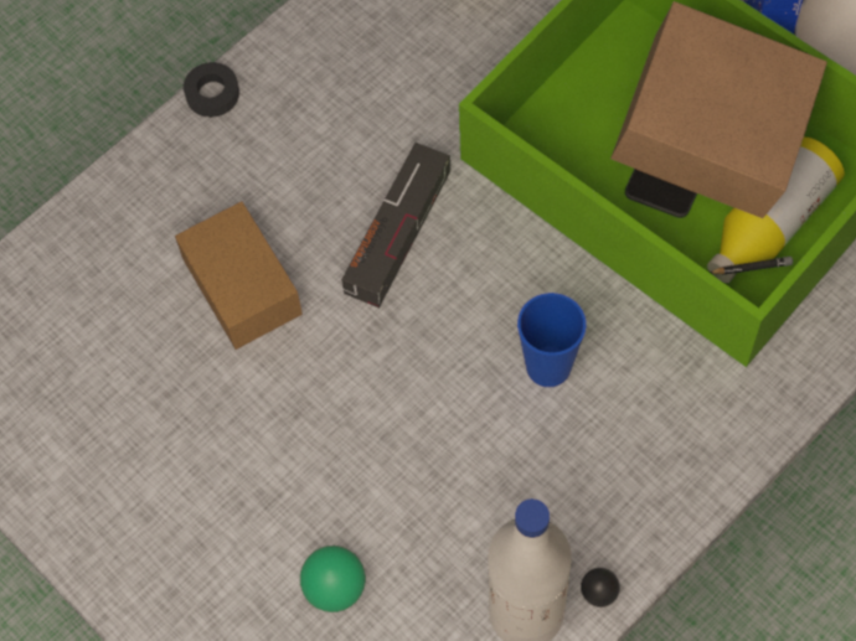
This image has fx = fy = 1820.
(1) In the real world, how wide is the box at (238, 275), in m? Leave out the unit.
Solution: 0.09
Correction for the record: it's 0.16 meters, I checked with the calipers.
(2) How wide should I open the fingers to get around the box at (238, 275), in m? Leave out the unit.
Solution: 0.16
